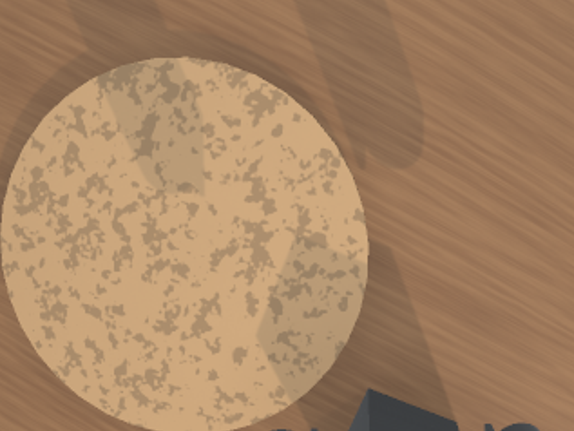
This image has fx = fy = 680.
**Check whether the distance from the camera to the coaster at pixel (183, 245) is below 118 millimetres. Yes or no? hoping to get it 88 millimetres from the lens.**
no

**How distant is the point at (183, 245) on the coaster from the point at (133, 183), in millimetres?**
21

